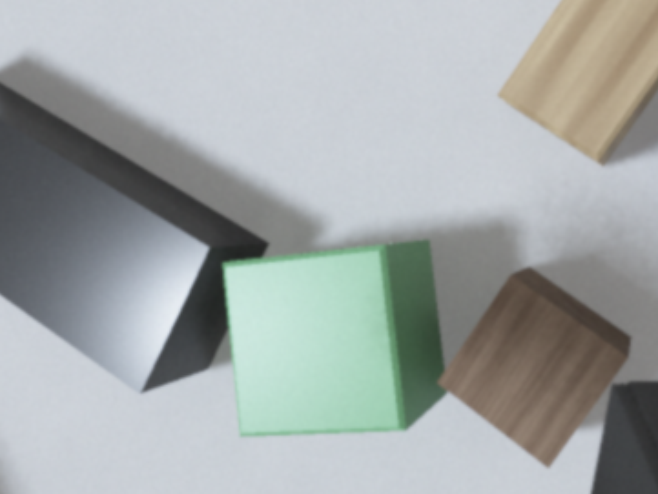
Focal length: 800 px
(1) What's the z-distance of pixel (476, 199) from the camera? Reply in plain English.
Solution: In camera coordinates, pixel (476, 199) has a depth of 0.177 m.
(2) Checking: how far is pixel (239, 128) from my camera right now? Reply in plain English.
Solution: Pixel (239, 128) has a depth from the camera of 0.199 m.
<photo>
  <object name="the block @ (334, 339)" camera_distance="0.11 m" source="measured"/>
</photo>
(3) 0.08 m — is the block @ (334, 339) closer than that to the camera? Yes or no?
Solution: no
